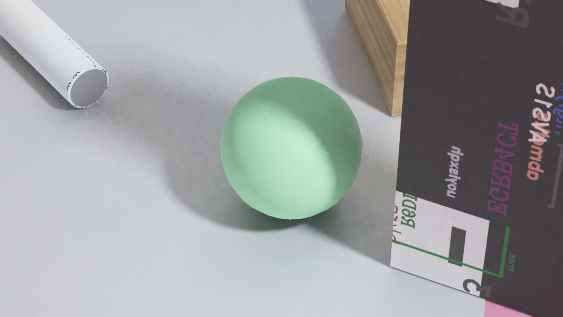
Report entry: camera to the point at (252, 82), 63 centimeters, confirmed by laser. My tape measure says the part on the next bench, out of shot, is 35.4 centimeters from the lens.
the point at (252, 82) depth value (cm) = 63
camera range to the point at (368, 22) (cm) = 62.7
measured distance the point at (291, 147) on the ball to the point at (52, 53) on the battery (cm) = 13.1
